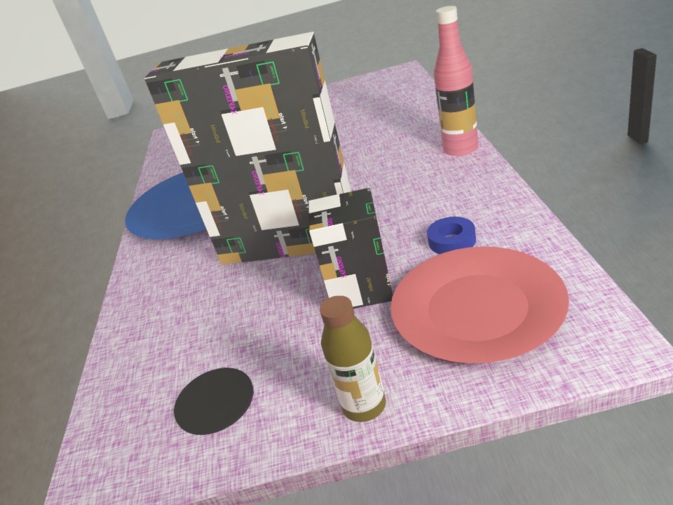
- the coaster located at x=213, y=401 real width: 9 centimetres
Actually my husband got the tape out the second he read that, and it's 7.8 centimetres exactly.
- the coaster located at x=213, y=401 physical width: 7.8 centimetres
